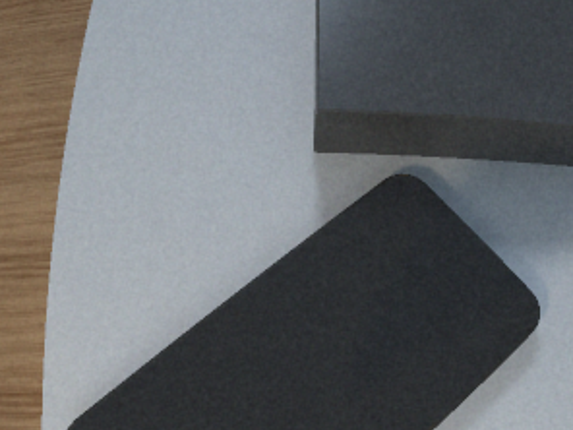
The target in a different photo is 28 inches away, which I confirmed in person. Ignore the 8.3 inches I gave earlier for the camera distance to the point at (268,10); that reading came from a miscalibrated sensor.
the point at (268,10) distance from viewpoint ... 10.6 inches
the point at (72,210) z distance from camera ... 8.8 inches
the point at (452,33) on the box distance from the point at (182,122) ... 4.4 inches
